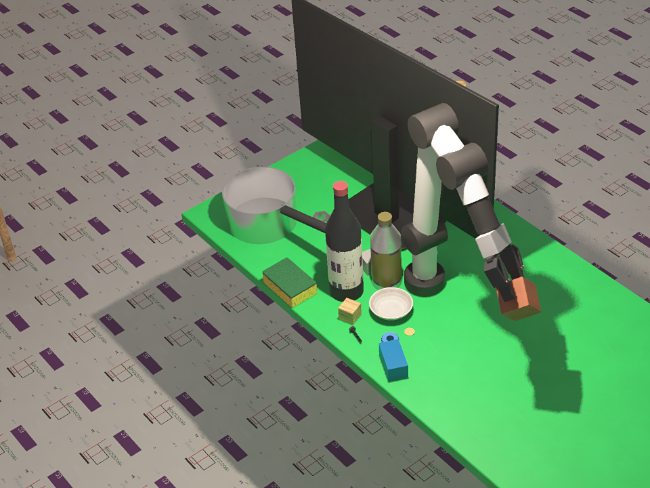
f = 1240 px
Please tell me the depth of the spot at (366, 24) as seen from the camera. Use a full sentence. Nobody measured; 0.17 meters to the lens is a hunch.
The spot at (366, 24) is at a depth of 4.78 meters.

